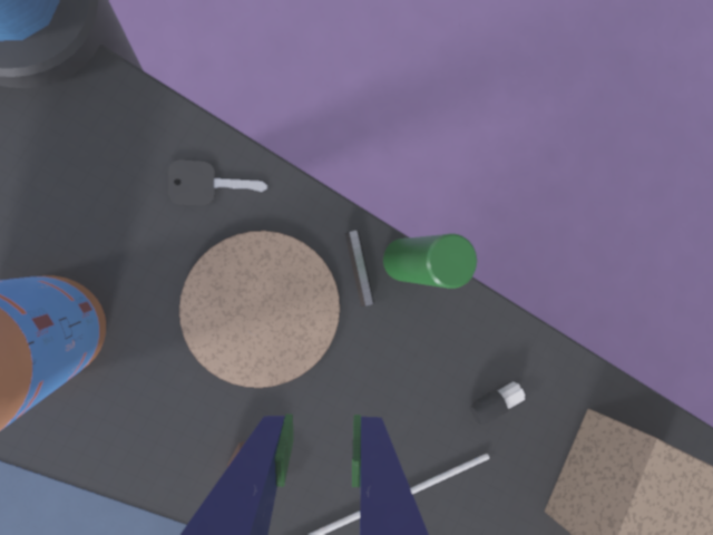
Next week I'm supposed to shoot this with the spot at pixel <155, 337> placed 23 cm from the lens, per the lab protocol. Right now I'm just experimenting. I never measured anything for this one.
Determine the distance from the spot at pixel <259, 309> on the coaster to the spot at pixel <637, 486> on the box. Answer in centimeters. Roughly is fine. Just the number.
25
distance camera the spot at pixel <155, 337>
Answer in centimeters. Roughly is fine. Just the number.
29
